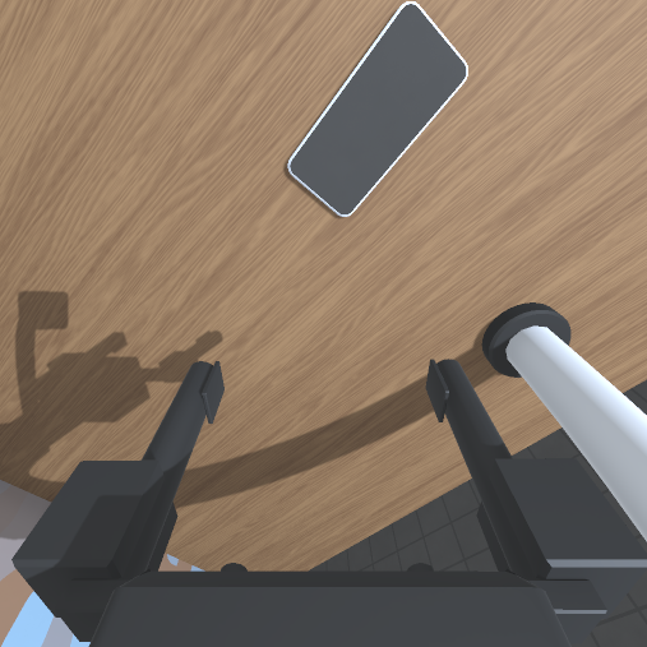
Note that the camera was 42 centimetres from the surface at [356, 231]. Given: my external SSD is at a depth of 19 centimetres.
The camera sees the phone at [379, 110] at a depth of 34.9 centimetres.
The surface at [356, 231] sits 42 centimetres from the camera.
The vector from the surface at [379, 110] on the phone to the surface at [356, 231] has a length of 12.7 centimetres.
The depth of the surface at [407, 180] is 39.3 centimetres.
